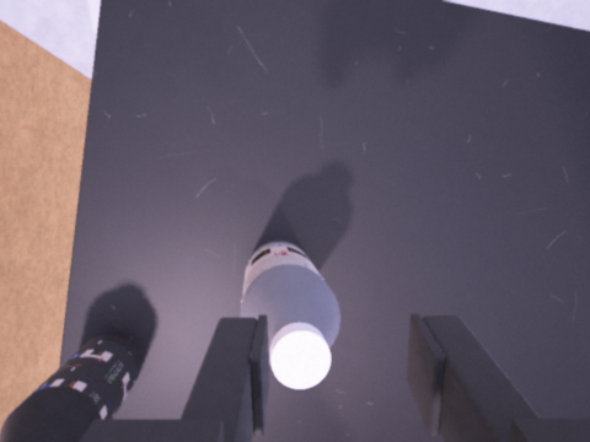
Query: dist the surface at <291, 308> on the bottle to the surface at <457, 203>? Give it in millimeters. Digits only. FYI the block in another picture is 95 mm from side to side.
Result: 259
